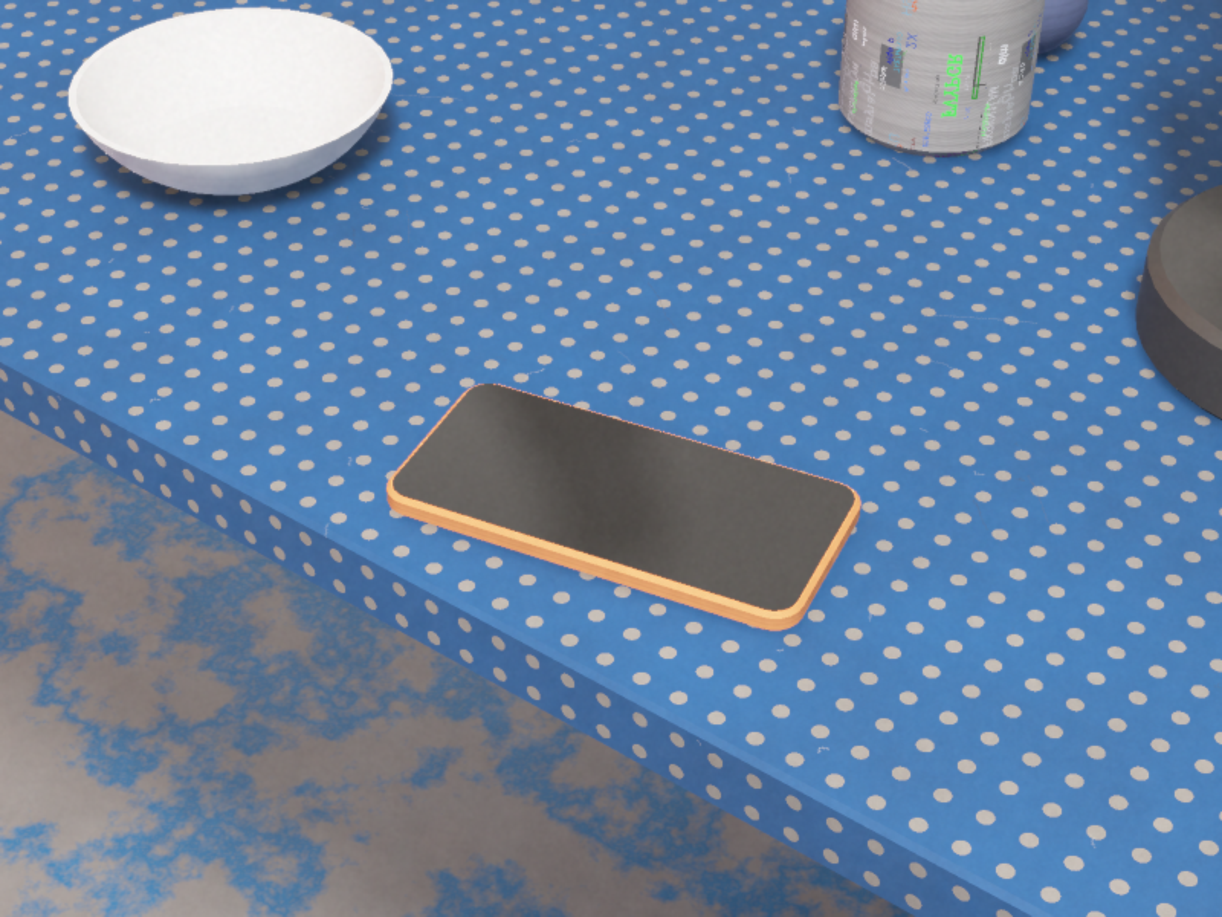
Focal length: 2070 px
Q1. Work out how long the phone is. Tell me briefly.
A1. It's 15.1 centimetres long.

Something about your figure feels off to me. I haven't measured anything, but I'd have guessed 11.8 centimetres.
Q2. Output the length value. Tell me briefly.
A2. 15.1 centimetres end to end.

